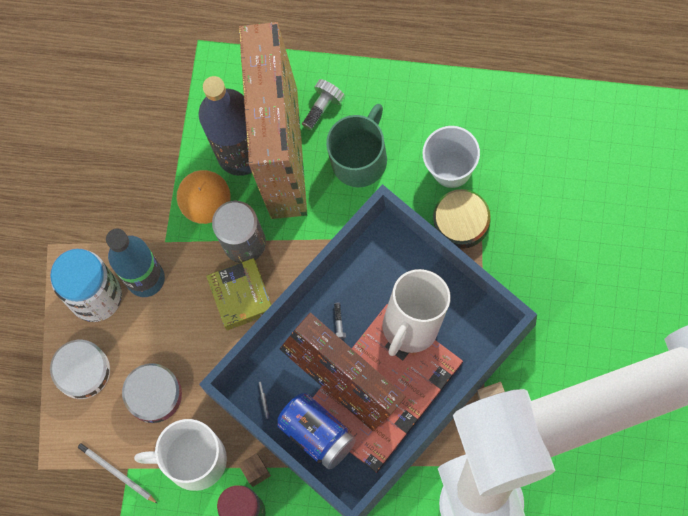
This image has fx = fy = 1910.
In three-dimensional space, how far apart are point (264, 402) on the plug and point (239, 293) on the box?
0.17 metres

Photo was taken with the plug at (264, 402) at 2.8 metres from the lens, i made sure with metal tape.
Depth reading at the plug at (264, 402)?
2.8 metres

